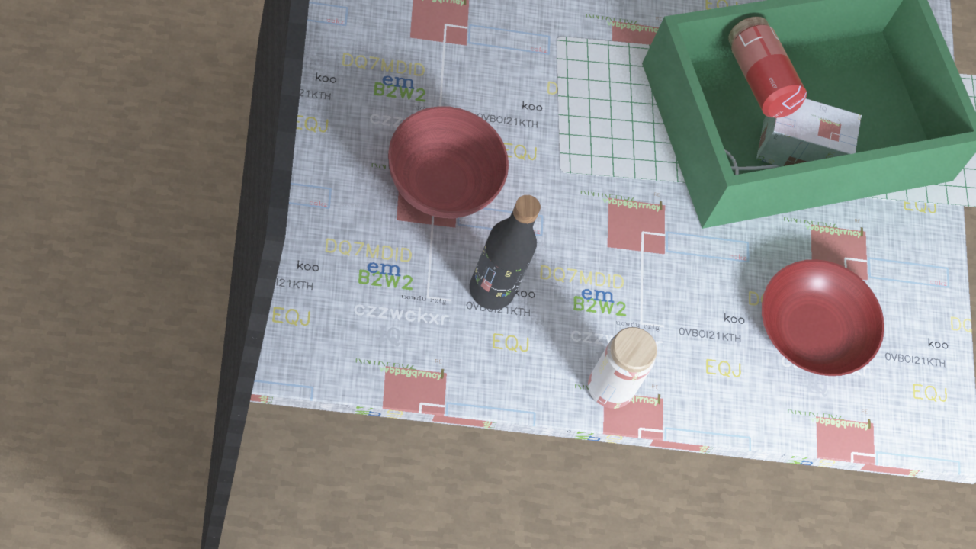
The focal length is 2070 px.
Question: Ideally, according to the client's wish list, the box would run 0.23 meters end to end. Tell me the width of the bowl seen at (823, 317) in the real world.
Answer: 0.17 meters

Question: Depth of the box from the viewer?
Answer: 2.75 meters

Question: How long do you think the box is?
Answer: 0.13 meters

